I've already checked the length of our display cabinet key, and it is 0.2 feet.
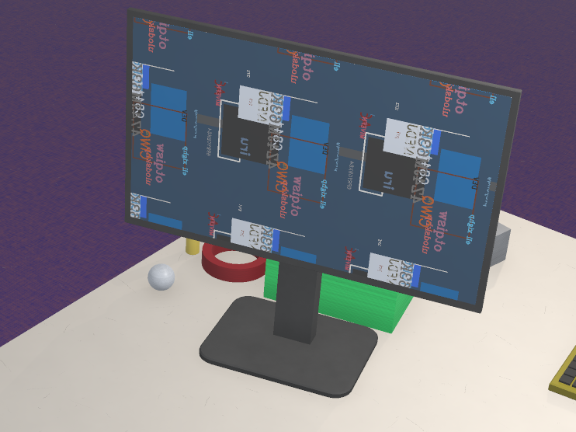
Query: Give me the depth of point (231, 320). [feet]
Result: approx. 6.1 feet
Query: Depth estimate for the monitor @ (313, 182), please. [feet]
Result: approx. 5.5 feet
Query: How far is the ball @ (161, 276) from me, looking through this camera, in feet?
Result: approx. 6.2 feet
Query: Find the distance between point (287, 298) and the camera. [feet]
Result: approx. 5.9 feet
